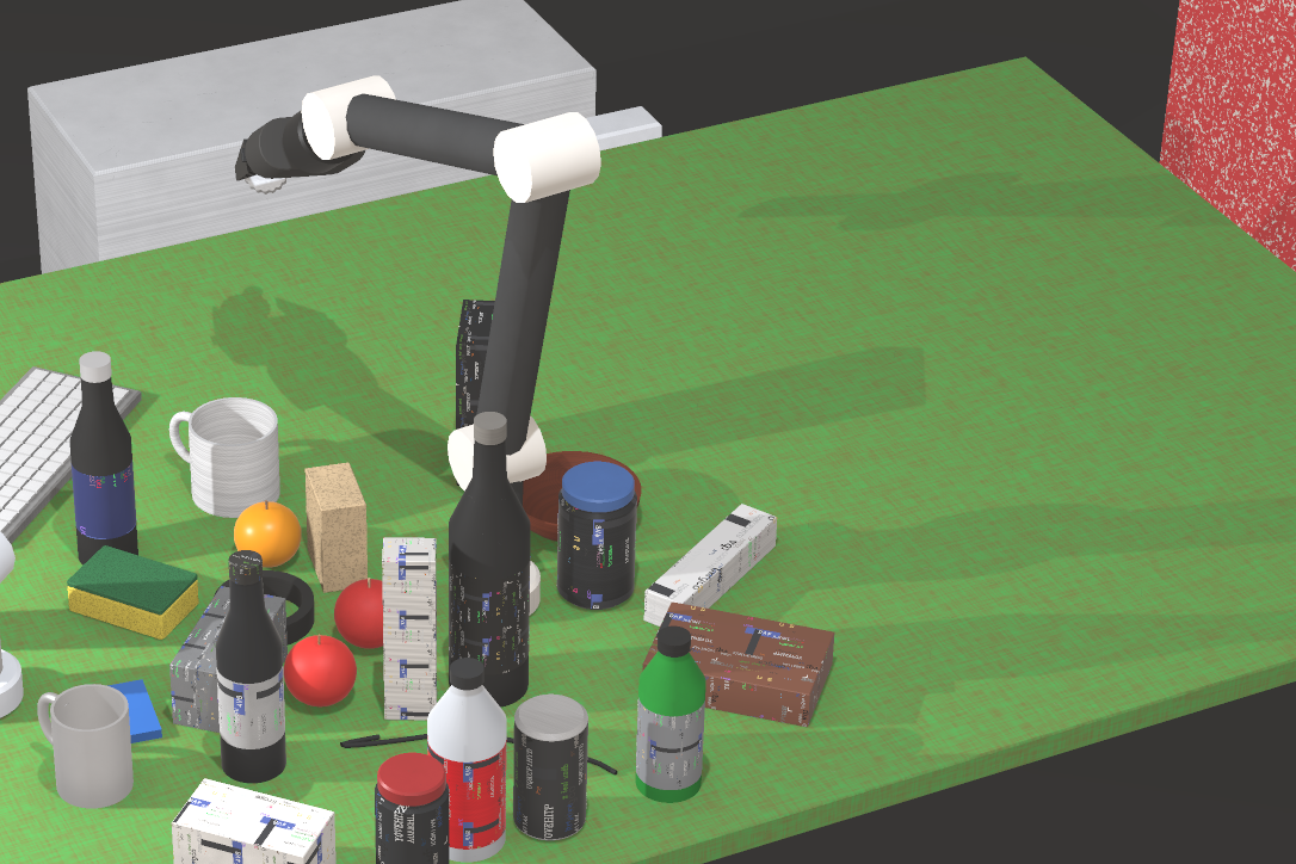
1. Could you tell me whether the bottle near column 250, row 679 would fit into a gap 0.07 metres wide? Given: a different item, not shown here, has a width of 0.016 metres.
yes
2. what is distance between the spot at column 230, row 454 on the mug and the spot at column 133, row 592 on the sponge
0.2 metres
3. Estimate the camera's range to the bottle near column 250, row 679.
3.21 metres
